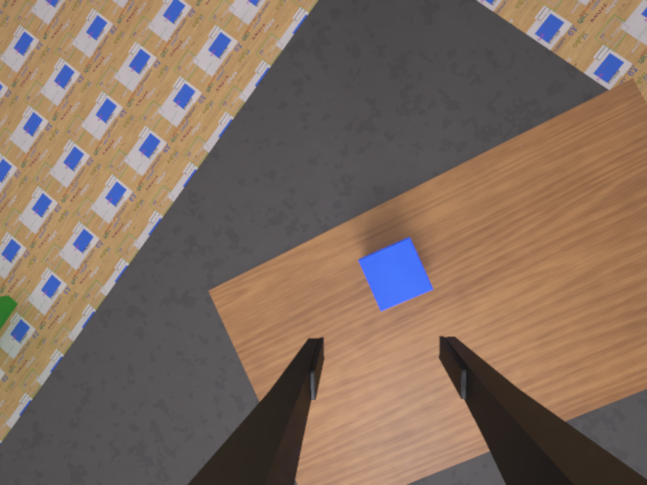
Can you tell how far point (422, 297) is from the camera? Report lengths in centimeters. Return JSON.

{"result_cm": 24.4}

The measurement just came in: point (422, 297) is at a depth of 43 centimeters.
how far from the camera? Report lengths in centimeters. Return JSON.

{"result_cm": 43}

